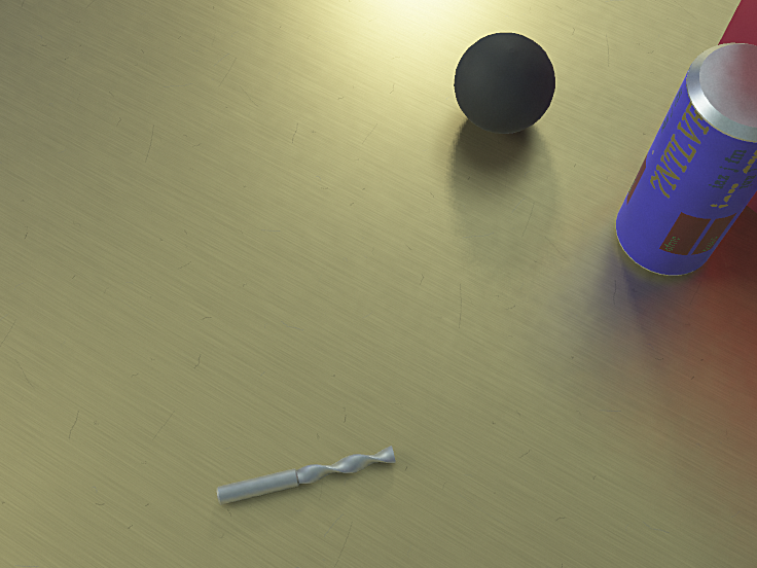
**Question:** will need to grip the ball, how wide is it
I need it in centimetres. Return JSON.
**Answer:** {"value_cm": 5.5}

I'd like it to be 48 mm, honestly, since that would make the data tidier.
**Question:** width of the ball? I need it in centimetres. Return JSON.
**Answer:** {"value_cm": 5.5}

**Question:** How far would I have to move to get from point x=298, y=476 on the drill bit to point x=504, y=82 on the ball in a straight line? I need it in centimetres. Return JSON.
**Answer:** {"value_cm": 22.8}

